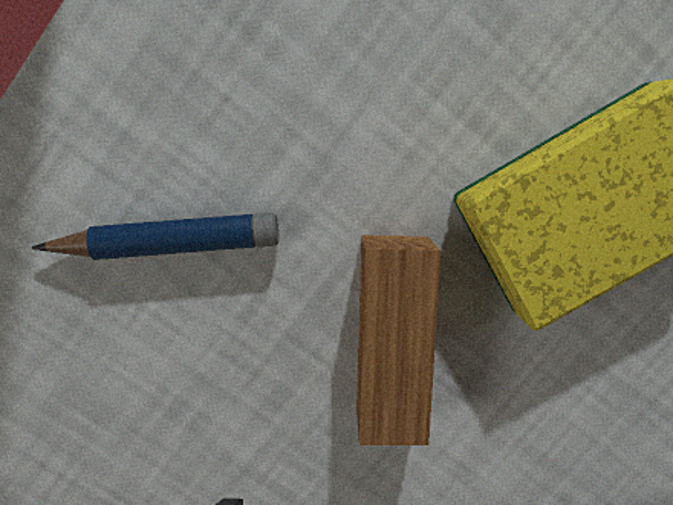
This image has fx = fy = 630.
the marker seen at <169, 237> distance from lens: 0.24 m
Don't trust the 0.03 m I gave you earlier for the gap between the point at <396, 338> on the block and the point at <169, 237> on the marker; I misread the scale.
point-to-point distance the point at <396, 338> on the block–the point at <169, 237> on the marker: 0.09 m
